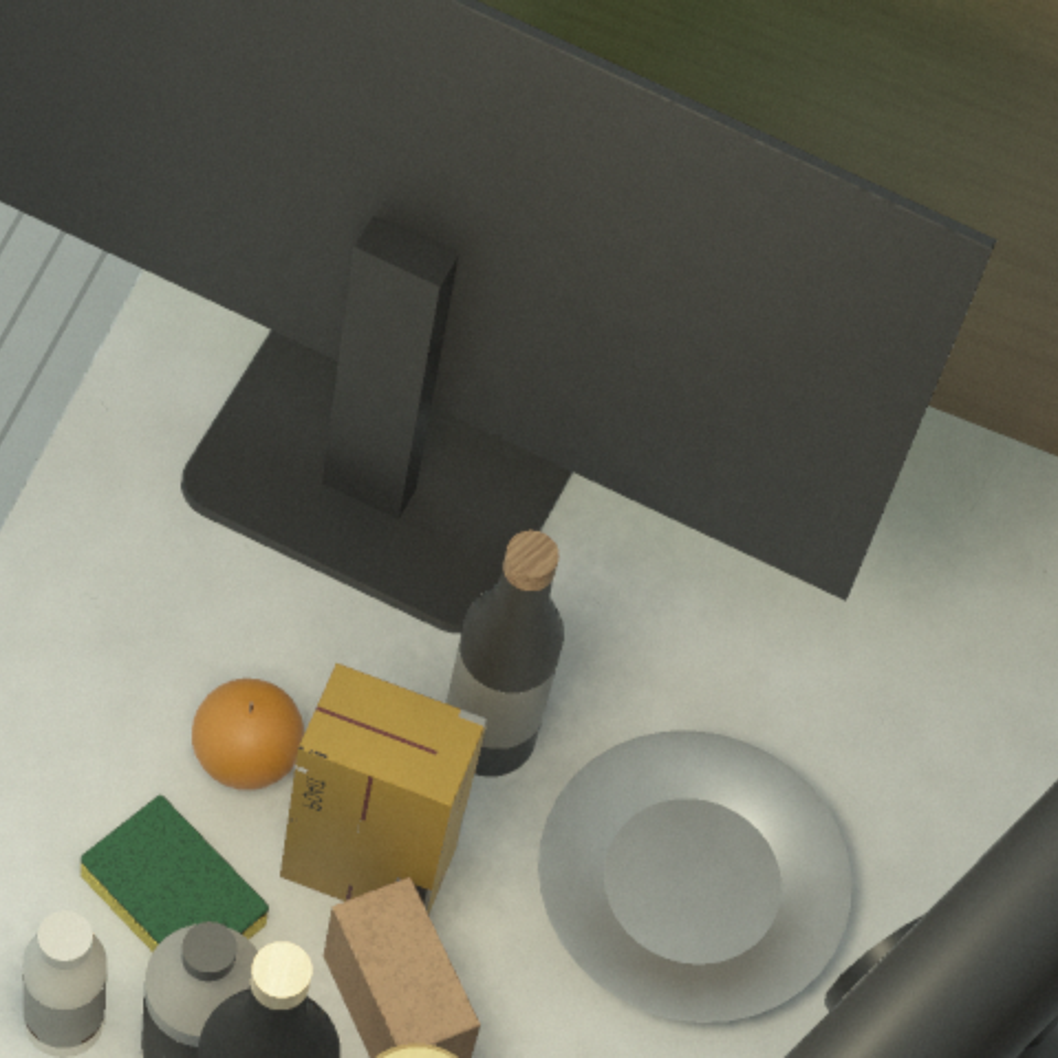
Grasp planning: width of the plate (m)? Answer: 0.19
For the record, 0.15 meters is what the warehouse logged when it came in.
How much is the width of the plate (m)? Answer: 0.15
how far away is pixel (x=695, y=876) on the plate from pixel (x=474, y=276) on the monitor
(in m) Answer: 0.31
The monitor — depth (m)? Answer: 1.57
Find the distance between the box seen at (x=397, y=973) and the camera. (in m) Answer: 1.55
